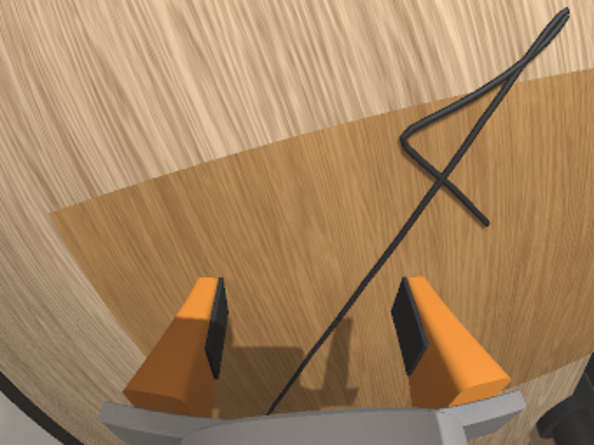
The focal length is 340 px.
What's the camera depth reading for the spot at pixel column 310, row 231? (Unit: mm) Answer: 176 mm
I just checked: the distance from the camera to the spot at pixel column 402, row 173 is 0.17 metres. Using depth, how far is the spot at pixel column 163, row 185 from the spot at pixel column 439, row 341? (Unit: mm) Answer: 158 mm
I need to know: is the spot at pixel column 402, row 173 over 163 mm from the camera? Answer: Yes
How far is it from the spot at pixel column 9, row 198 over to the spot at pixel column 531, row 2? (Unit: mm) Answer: 360 mm
